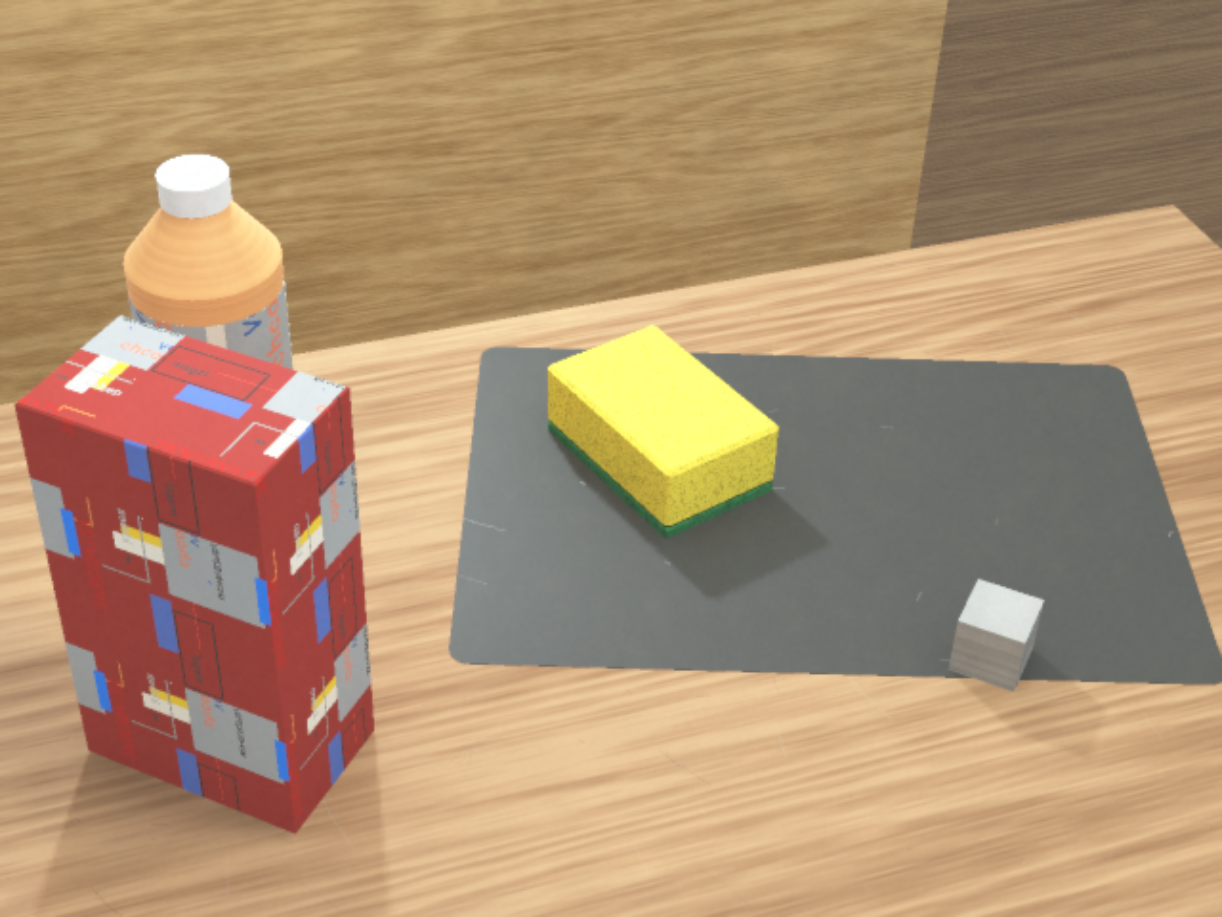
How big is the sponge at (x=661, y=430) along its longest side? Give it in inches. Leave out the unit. 4
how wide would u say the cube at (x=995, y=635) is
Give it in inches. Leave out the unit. 1.2
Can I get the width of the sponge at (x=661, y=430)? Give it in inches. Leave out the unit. 2.7
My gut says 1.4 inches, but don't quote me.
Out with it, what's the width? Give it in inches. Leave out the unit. 2.7
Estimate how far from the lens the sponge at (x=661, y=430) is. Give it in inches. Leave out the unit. 32.3
